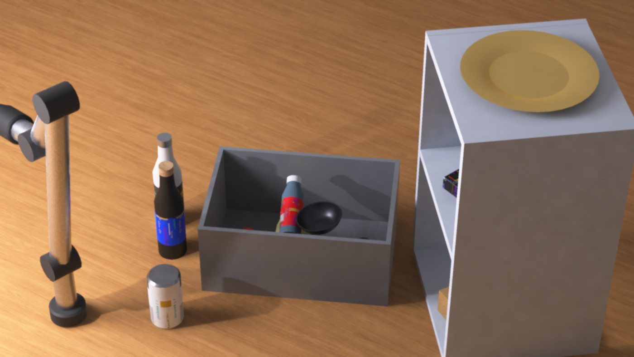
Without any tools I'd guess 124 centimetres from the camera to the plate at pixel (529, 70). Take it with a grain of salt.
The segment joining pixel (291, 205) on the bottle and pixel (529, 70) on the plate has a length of 61 centimetres.
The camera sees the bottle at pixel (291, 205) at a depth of 296 centimetres.
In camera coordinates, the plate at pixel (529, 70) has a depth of 261 centimetres.
